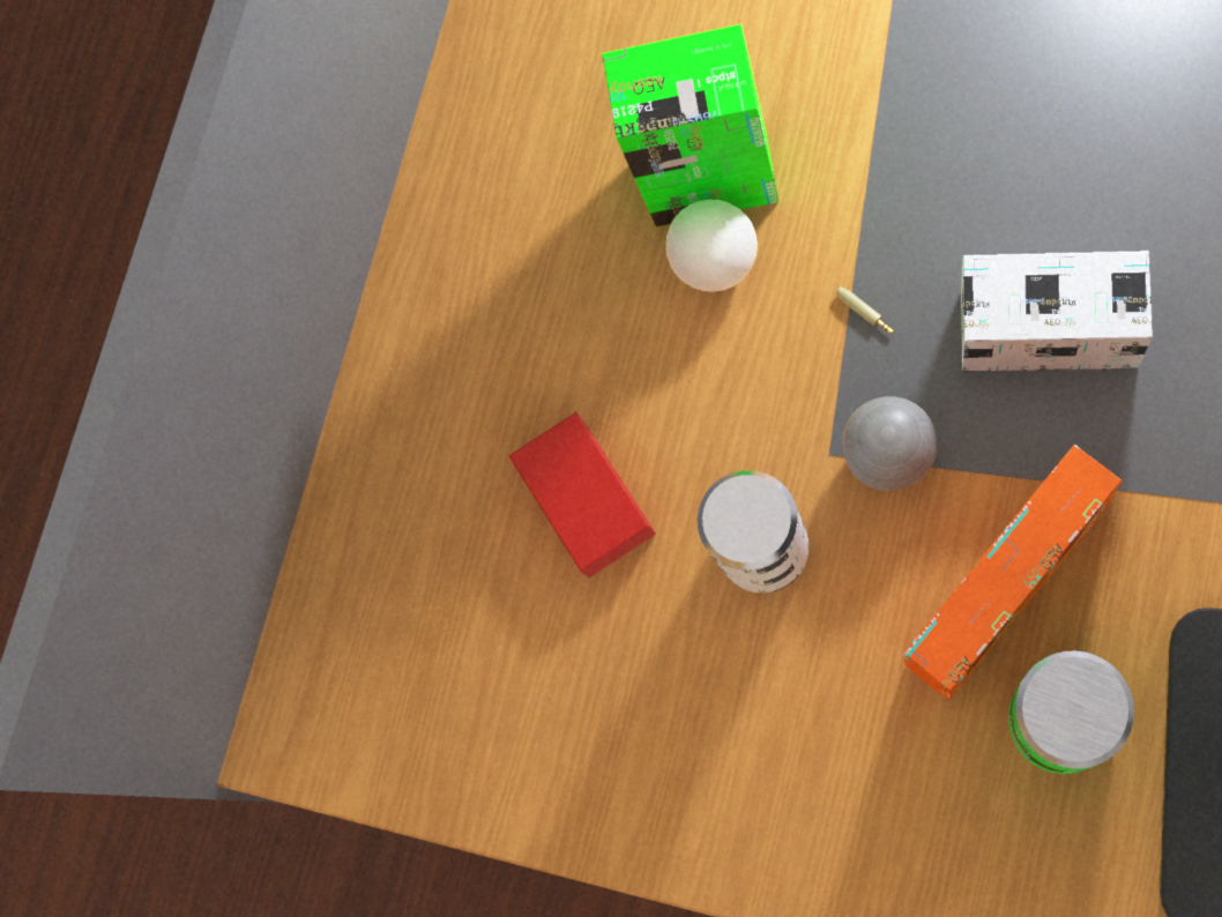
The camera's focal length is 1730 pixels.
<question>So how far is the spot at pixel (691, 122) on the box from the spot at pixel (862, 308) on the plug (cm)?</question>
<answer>About 20.9 cm apart.</answer>
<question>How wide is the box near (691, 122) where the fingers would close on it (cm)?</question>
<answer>Looks like 9.6 cm.</answer>
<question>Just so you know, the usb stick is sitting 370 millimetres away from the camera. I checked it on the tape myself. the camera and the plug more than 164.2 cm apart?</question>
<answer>no</answer>
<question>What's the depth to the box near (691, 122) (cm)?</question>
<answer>Approximately 113.4 cm.</answer>
